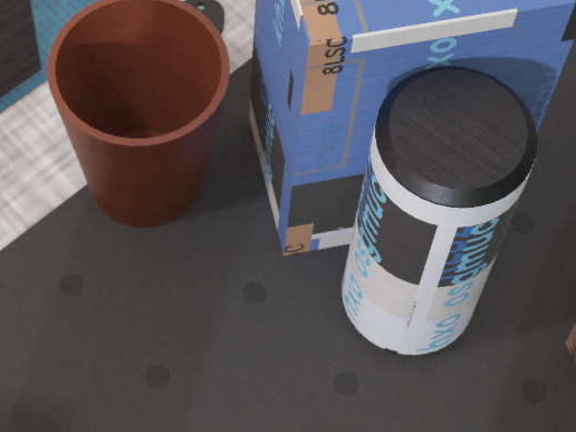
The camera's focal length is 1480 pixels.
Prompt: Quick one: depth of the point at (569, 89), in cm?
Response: 64.7

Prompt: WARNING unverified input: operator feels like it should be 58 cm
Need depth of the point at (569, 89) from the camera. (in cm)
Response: 64.7

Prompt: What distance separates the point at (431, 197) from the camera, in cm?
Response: 47

